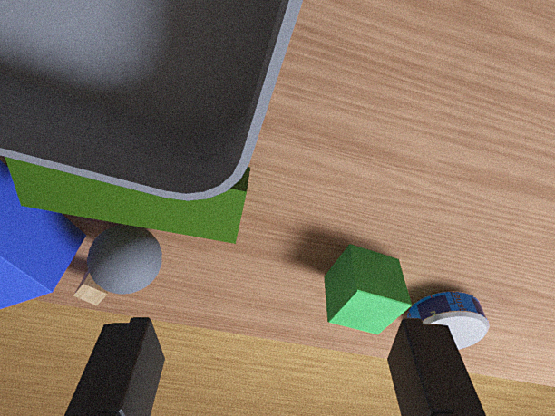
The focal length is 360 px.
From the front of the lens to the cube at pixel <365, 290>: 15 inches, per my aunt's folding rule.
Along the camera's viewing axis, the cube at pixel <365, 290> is 15 inches out.
